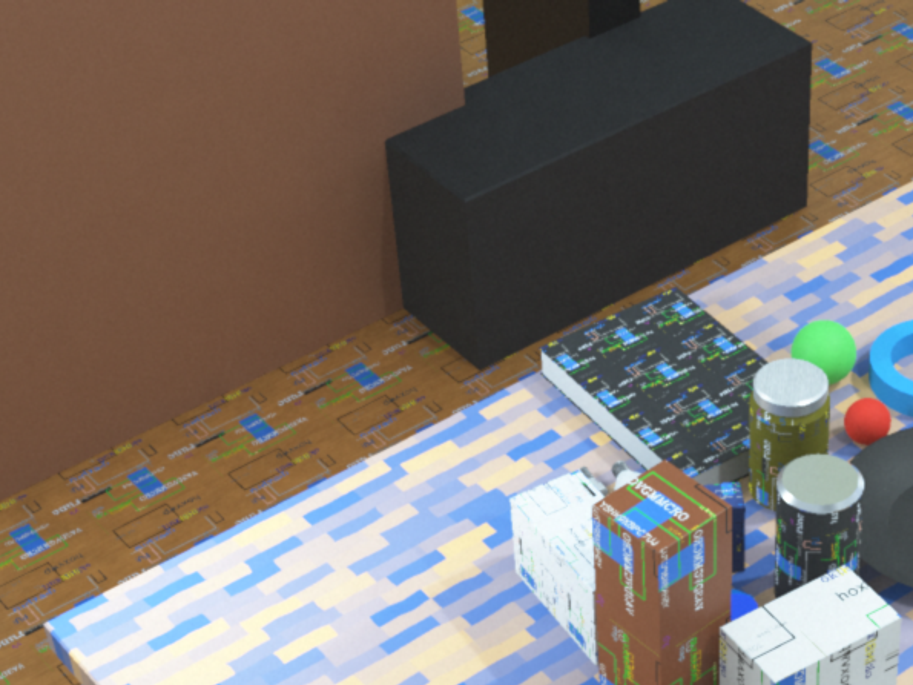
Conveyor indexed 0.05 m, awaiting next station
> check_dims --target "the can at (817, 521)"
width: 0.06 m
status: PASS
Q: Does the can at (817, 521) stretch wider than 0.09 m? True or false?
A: false
